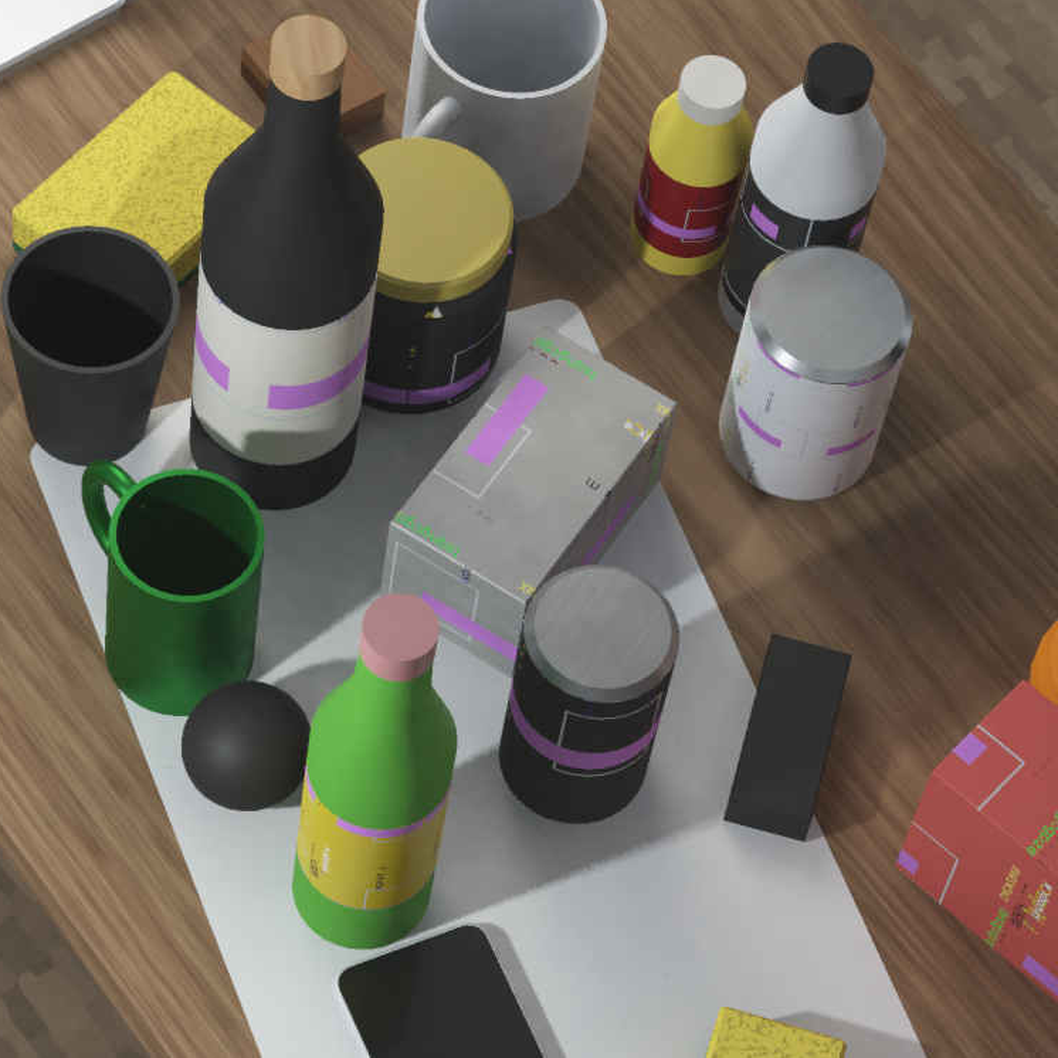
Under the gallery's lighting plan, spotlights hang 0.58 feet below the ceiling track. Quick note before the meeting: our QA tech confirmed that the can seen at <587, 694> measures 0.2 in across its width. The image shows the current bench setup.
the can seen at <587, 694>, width Roughly 0.2 feet. The 0.2 in figure must have the wrong number or unit.
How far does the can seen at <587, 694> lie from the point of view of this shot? about 6 feet
